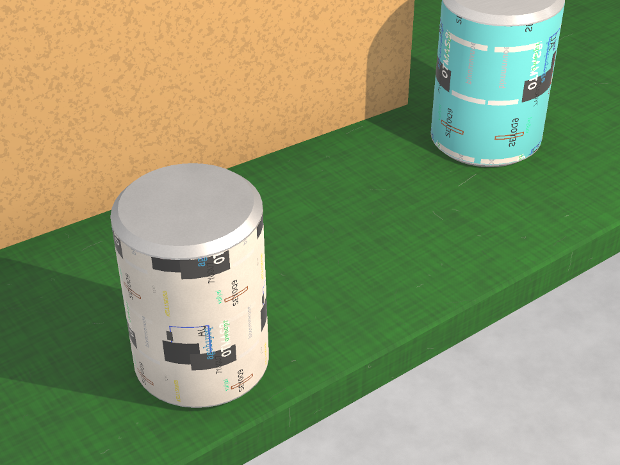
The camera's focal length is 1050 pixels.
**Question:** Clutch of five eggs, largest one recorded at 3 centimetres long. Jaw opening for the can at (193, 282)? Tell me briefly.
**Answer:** It's about 7 centimetres across.

